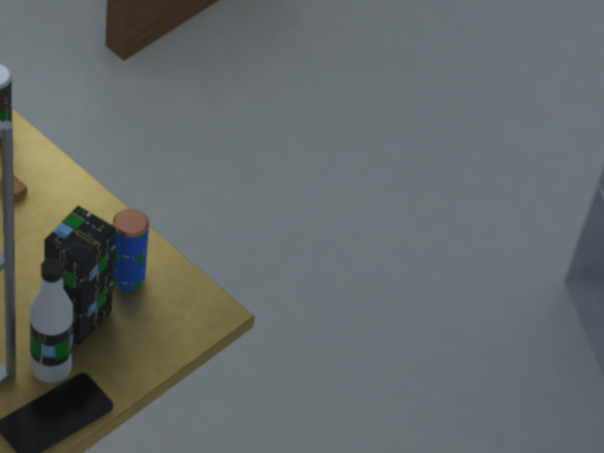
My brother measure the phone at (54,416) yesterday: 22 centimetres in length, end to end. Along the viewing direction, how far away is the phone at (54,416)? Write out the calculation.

Real size = 22.0 cm (as stated)
Endpoints: (8, 443), (100, 388)
Size in pixels = √((100 - 8)² + (443 - 388)²) = 107 px
Focal length ≈ 2010 px
Depth = focal length · real size / size in pixels = 2010 · 22.0 / 107 = 413.3 cm
